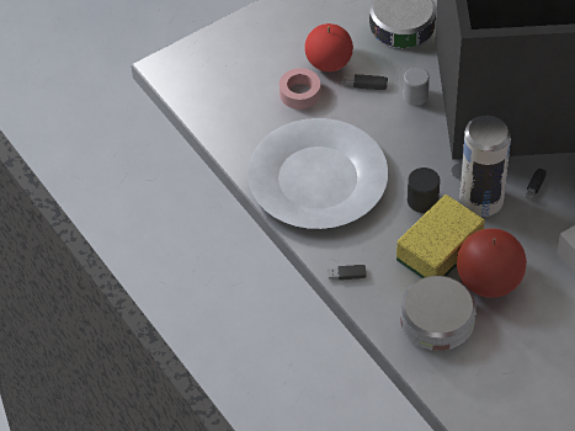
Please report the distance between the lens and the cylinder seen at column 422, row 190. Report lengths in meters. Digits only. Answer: 2.19
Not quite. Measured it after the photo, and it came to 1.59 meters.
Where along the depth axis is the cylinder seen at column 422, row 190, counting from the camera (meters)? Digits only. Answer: 1.59
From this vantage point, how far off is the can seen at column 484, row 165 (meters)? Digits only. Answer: 1.55
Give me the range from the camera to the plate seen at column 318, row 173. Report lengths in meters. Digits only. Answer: 1.64
